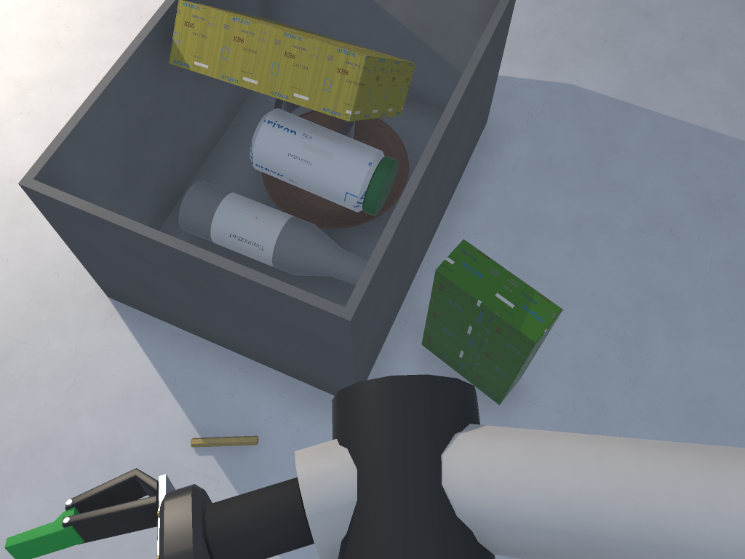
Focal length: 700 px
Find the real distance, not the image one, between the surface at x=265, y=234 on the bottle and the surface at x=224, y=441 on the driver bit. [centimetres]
About 21.6 cm.
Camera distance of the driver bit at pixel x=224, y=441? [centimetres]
The camera is 69.3 cm from the driver bit at pixel x=224, y=441.
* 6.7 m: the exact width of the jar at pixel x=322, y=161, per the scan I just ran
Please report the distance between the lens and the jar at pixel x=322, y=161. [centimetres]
71 cm.
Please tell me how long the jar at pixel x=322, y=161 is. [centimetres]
15.2 cm or so.
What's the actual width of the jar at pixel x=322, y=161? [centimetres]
6.7 m can't be right. It looks like about 6.7 cm.
